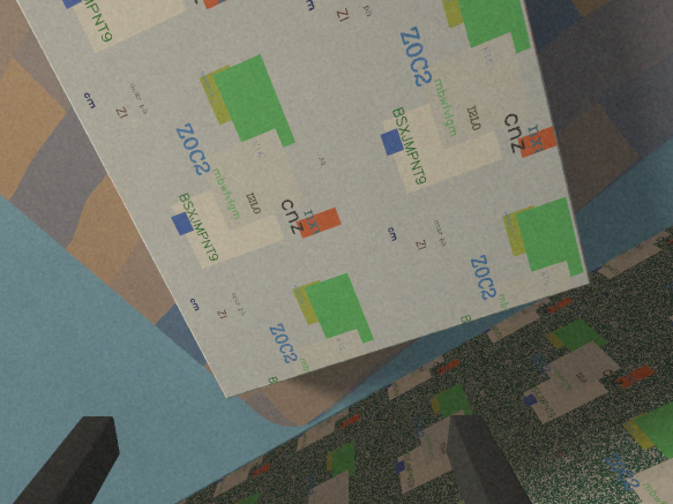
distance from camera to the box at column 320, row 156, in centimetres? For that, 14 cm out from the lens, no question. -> 14 cm
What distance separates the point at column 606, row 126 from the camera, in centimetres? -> approximately 15.9 cm
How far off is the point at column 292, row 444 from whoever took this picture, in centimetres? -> approximately 67.2 cm
